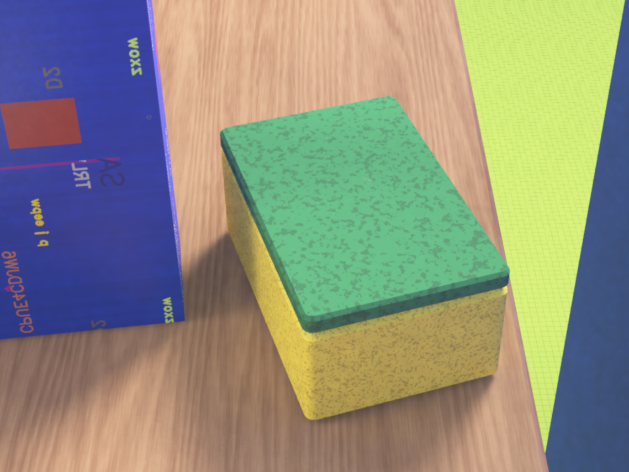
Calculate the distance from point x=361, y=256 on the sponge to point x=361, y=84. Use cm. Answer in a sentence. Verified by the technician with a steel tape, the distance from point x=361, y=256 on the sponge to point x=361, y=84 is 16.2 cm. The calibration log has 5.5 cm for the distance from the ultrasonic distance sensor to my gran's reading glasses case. The straight-line distance between point x=361, y=256 on the sponge and point x=361, y=84 is 16.2 cm.
